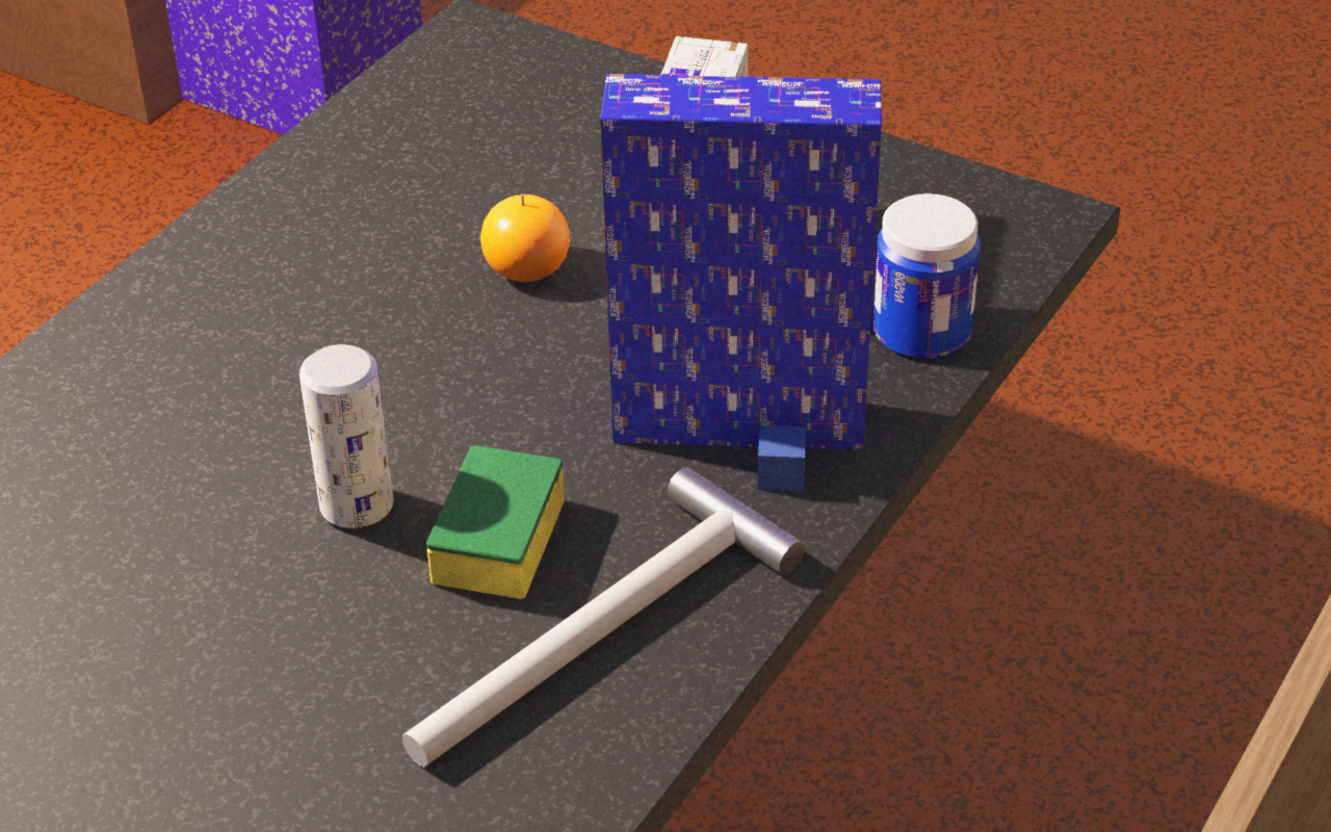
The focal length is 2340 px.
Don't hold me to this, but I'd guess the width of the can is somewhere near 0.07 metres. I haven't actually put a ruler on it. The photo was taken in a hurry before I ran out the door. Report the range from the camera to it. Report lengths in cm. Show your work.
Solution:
True size ~ 5.2 cm
Edges: (310, 441), (384, 432)
Size in pixels = sqrt((384 - 310)**2 + (441 - 432)**2) = 75 px
Distance from the camera = focal length * true size / size in pixels = 2340 * 5.2 / 75 = 162.2 cm
